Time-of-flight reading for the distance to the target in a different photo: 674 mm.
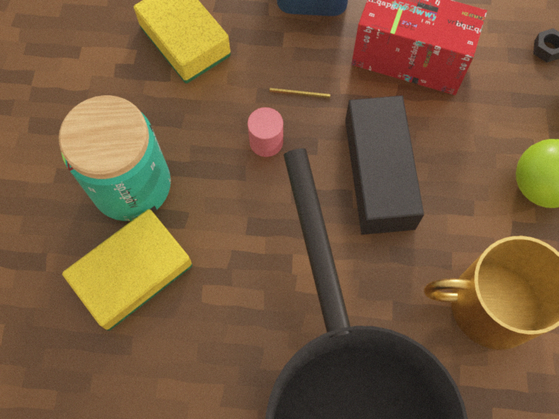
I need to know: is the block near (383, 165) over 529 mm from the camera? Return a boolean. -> True
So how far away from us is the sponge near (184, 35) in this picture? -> 758 mm
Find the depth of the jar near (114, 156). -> 612 mm
